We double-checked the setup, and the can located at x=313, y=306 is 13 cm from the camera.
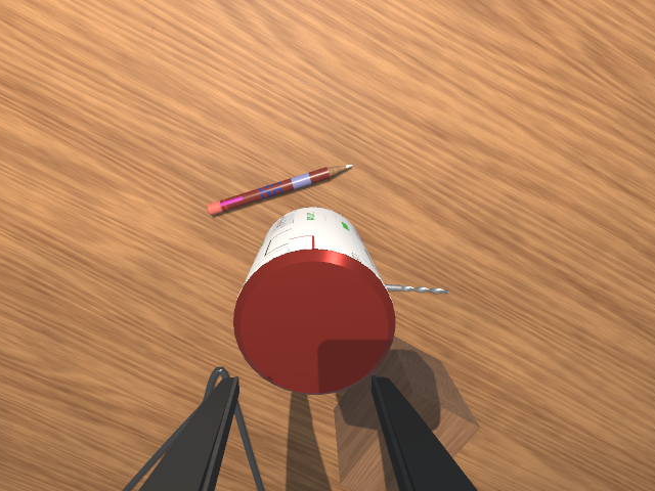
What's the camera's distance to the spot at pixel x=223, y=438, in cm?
7.6 cm
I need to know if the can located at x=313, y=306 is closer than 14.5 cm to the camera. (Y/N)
Y
